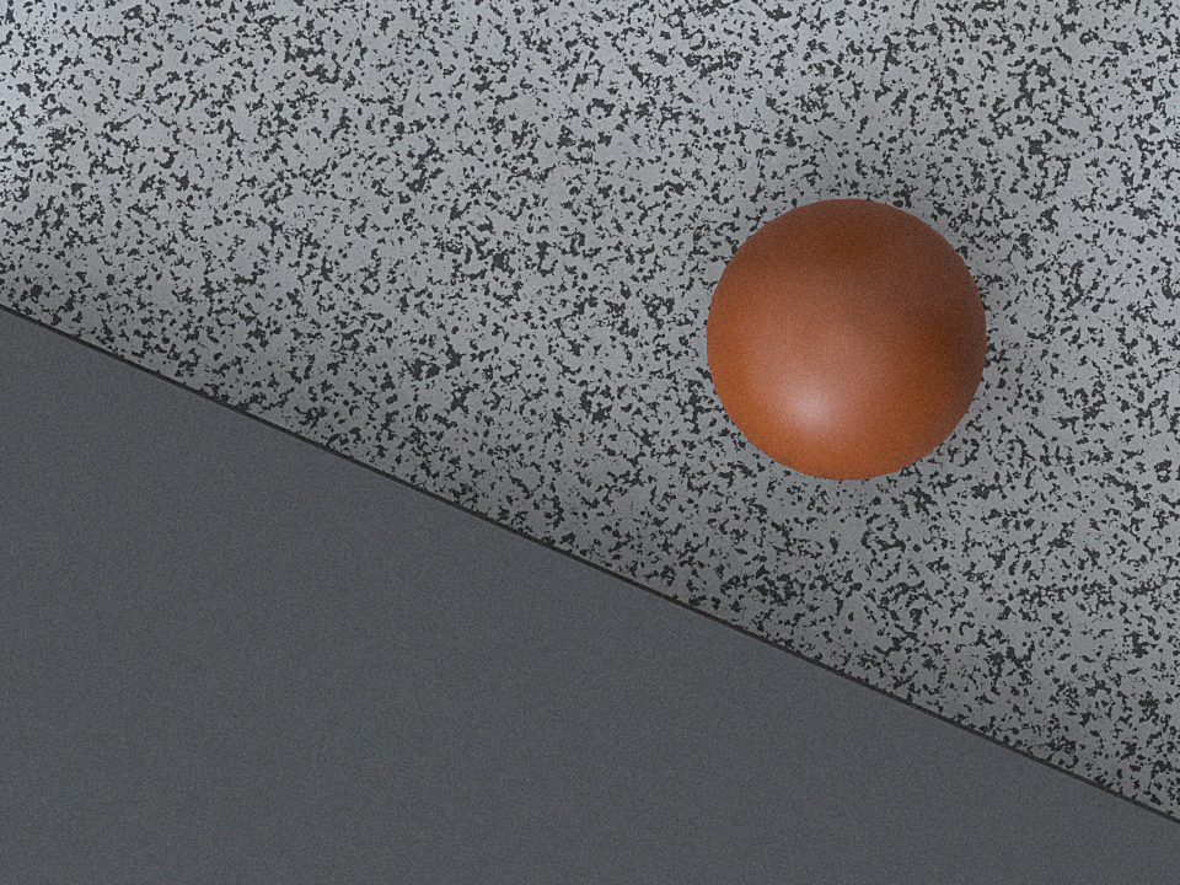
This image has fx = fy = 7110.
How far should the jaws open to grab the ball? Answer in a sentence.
I'd estimate 45 millimetres.
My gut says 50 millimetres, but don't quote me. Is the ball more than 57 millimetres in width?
no
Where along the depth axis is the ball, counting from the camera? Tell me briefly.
Somewhere near 1129 millimetres.
